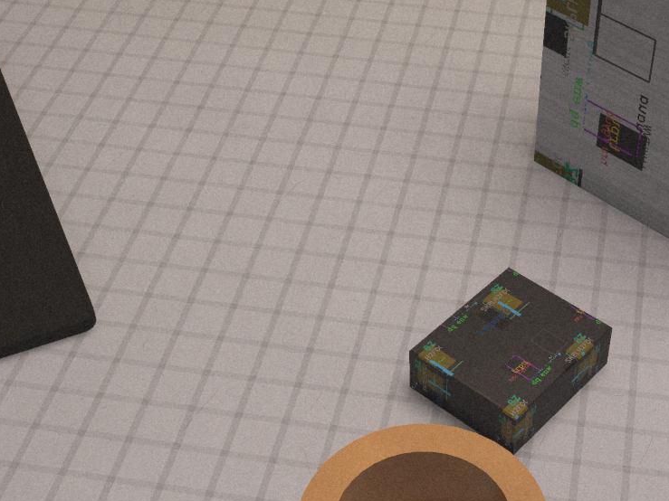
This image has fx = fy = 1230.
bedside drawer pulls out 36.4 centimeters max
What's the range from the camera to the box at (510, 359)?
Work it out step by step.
Physical span ≈ 8.4 cm
Endpoints: (451, 413), (565, 301)
Span in the image = sqrt((565 - 451)^2 + (413 - 301)^2) = 160 px
Depth = focal length * physical span / span in the image = 1230 * 8.4 / 160 = 64.6 cm
